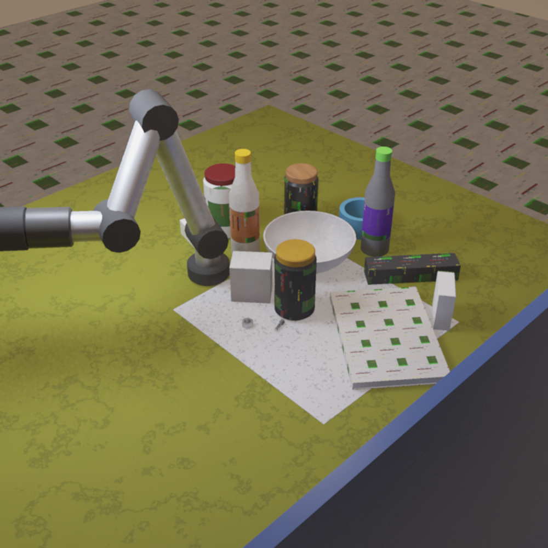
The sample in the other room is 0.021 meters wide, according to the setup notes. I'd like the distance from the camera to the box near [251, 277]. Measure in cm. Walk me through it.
Physical size ≈ 7.8 cm
Edge pixels: (230, 276), (272, 278)
Size in the image = √((272 − 230)² + (278 − 276)²) = 42 px
Focal length ≈ 750 px
Depth = focal length × physical size ÷ size in the image = 750 × 7.8 ÷ 42 = 139.3 cm
